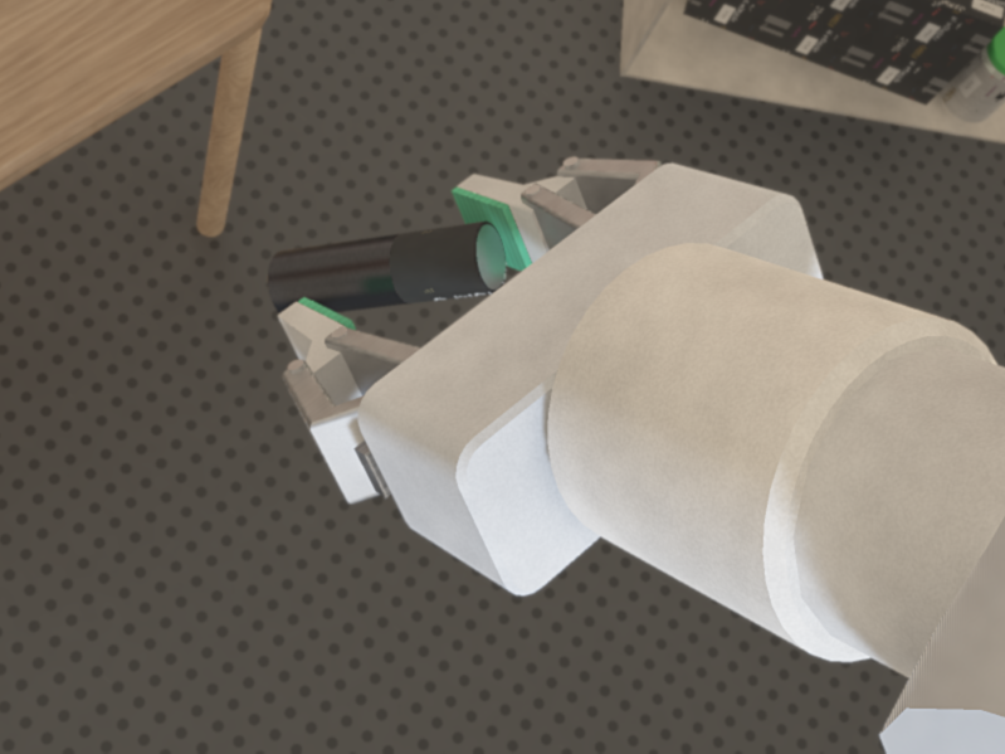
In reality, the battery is 20 millimetres wide.
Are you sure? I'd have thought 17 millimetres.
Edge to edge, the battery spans 20 millimetres.
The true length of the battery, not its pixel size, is 73 millimetres.
